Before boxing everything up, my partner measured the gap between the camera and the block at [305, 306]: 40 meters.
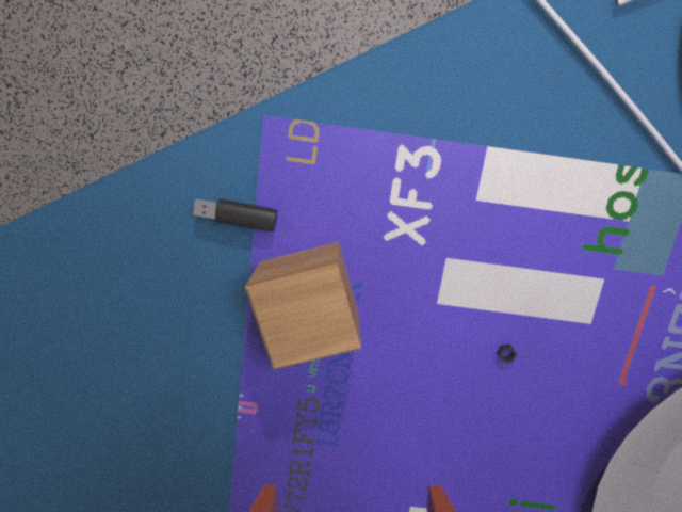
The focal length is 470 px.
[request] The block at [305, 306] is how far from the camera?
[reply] I think there's been a mix-up: it looks like 0.228 meters, not 40 meters.
